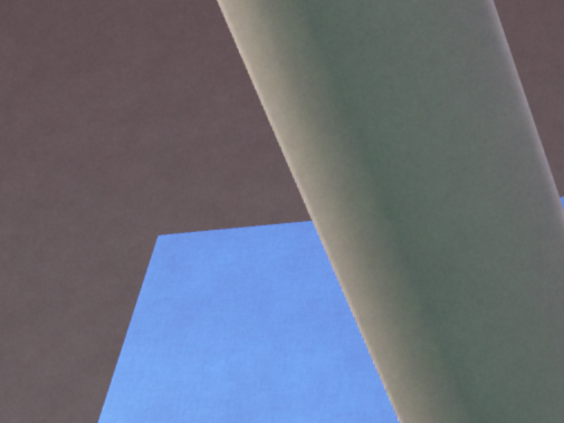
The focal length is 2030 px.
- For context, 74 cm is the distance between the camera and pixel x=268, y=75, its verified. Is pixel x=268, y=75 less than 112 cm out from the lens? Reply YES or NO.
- YES.
